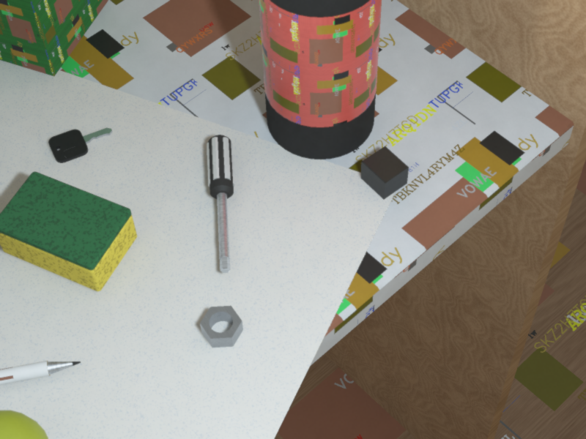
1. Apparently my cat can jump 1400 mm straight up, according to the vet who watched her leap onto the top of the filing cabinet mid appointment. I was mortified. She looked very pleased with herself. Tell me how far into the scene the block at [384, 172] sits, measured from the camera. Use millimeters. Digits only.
809
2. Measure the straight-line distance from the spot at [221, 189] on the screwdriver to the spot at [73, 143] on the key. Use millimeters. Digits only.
136
